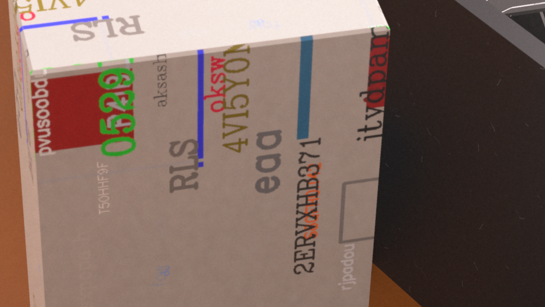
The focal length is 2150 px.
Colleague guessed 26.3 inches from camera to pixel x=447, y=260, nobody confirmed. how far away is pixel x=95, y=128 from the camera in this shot 19.9 inches.
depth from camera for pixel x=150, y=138 20.1 inches.
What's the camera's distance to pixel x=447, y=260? 25.4 inches.
